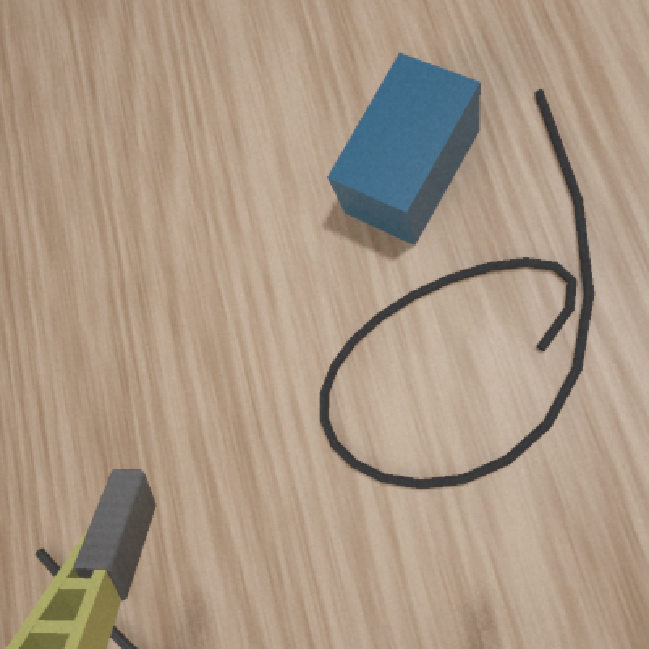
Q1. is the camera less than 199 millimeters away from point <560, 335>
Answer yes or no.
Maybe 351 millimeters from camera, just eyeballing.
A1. no

